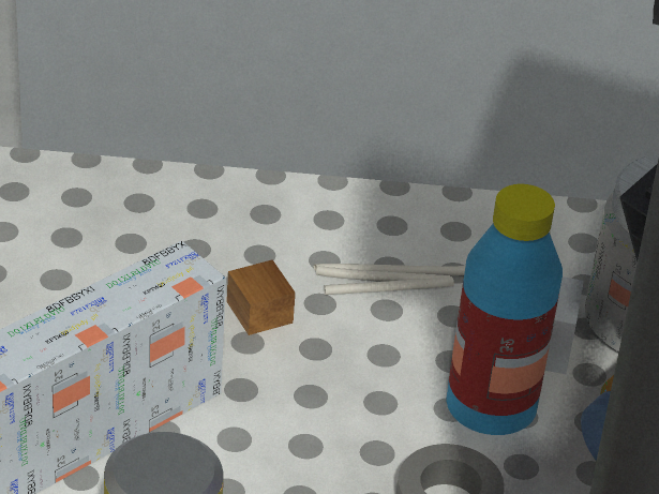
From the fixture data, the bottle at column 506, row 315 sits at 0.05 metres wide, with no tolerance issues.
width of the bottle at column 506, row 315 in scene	0.05 metres
